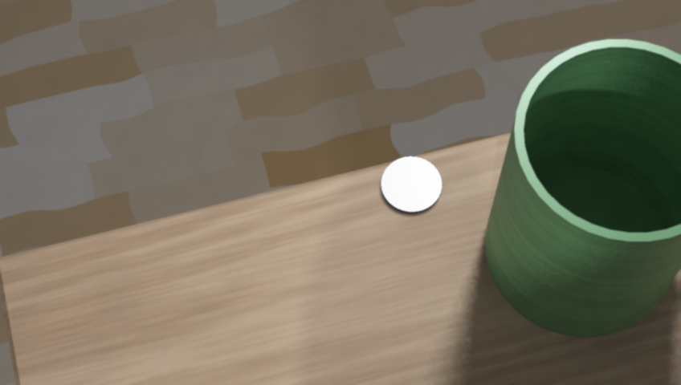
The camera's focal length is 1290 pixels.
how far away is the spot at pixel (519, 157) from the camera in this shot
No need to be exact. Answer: approx. 42 centimetres
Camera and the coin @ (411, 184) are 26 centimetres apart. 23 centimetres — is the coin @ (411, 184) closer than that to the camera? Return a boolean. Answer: false
